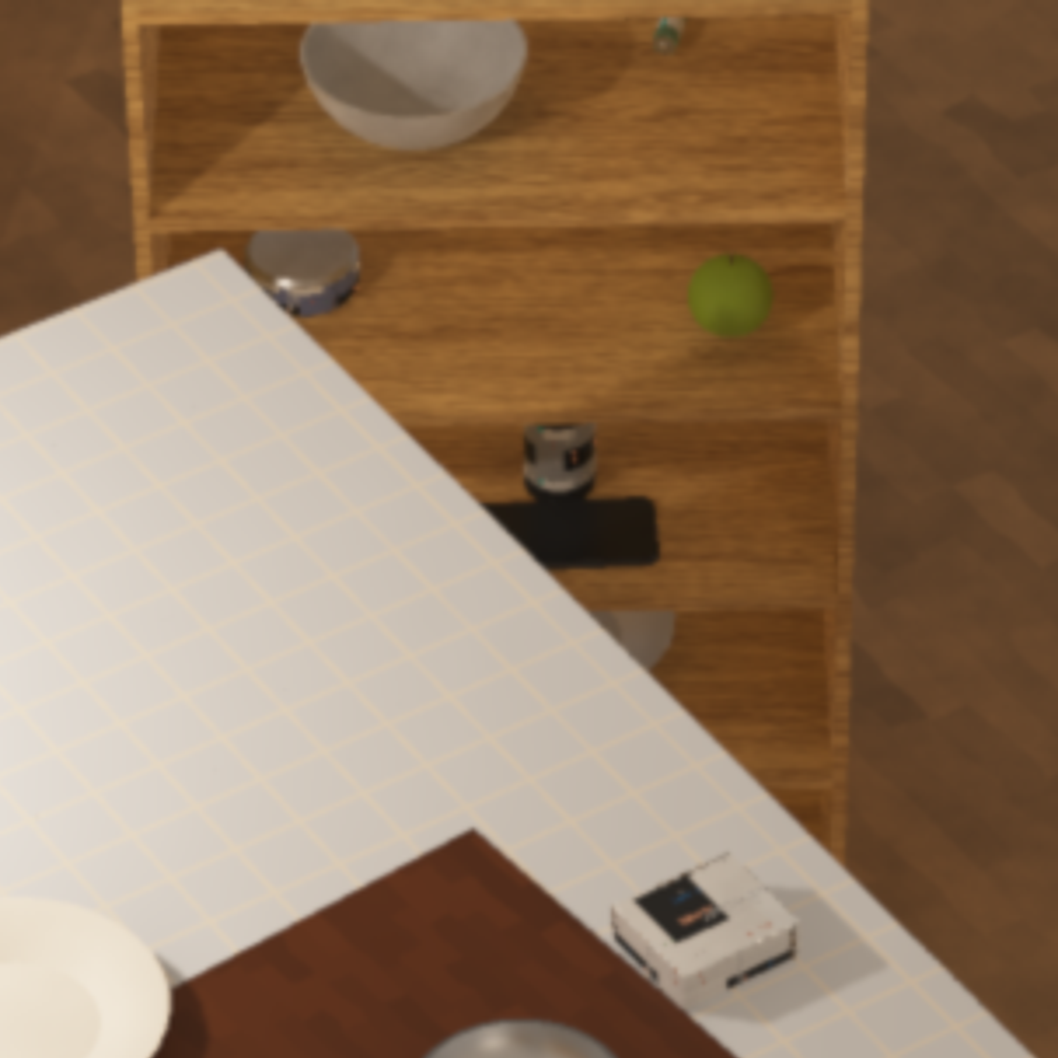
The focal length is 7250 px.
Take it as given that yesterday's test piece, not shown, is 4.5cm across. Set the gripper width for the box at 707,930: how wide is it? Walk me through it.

Depth ≈ 435.8 cm
Edge pixels: (636, 963), (775, 898)
Apparent span = sqrt((775 - 636)^2 + (963 - 898)^2) = 153 px
Physical span = depth * apparent span / focal length = 435.8 * 153 / 7250 = 9.2 cm
